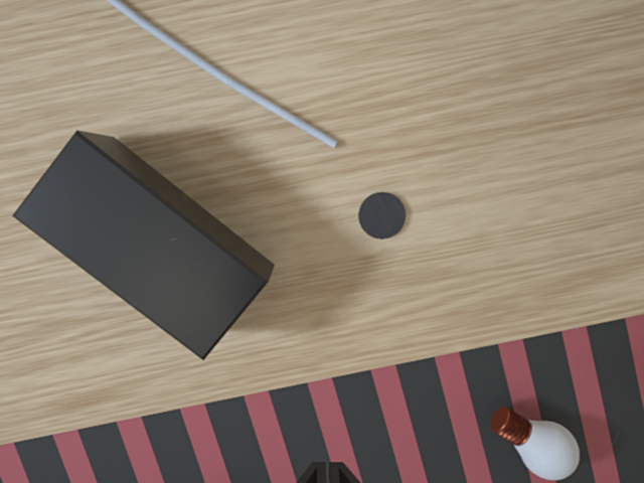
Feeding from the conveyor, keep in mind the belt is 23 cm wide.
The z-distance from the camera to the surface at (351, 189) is 21 cm.
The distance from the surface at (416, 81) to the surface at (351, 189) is 5 cm.
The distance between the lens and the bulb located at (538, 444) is 20.8 cm.
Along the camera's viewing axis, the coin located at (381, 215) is 21 cm out.
